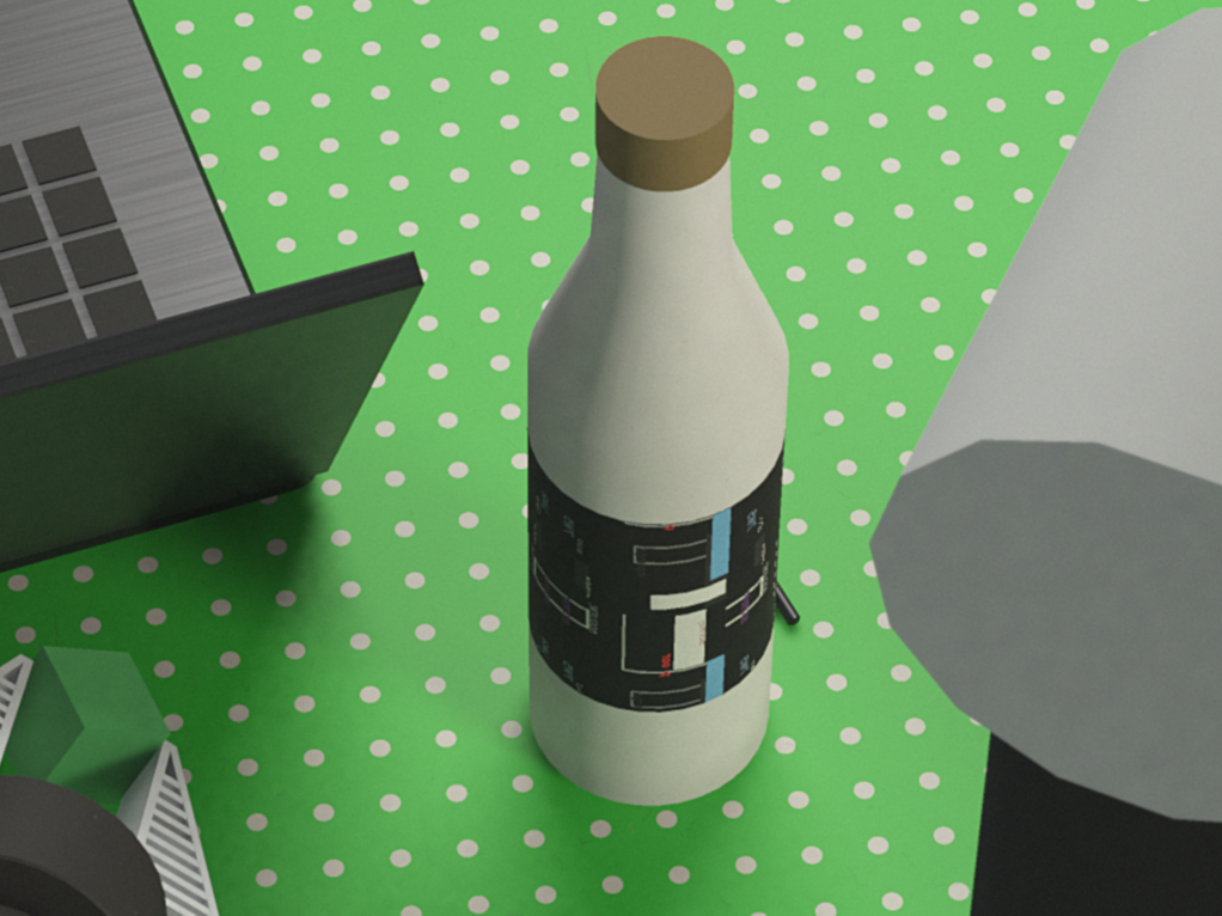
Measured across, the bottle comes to 5.9 cm.
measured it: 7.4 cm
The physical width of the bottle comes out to 7.4 cm.
